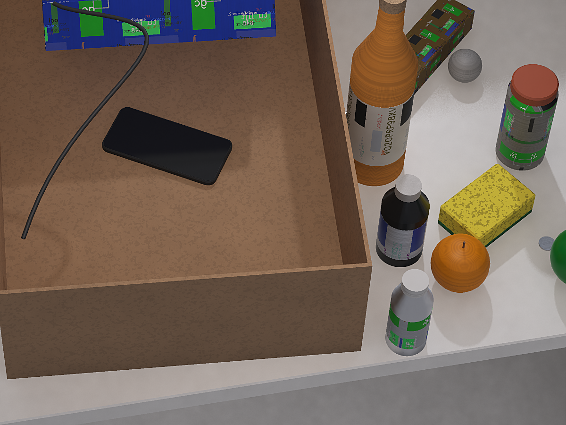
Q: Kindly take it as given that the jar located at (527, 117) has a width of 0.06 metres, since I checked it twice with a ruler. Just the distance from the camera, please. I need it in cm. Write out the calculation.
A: Real size = 6.0 cm, as given
Opposite edges: (503, 112), (552, 122)
Size in pixels = √((552 − 503)² + (122 − 112)²) = 50 px
Focal length ≈ 2010 px
Depth = focal length × real size / size in pixels = 2010 × 6.0 / 50 = 241.2 cm
